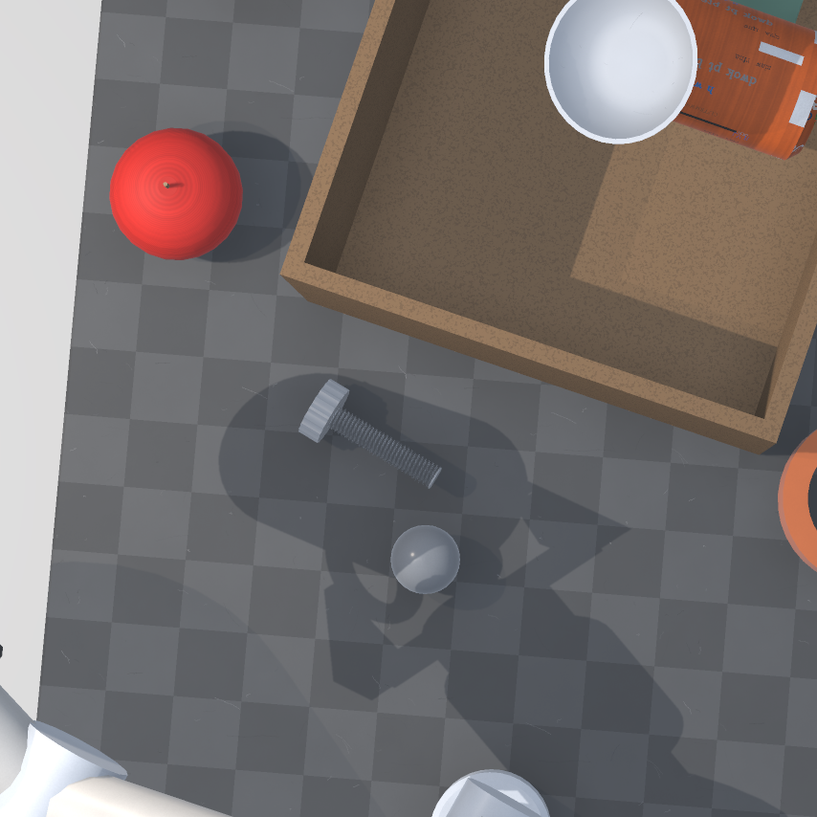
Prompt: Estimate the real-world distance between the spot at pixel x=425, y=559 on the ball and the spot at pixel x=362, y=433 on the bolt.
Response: Roughly 0.09 metres in a straight line.

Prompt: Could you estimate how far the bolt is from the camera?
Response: I'd estimate 1.83 metres.

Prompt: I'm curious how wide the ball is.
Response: 0.04 metres wide.

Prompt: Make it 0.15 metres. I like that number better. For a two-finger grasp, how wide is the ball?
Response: roughly 0.04 metres

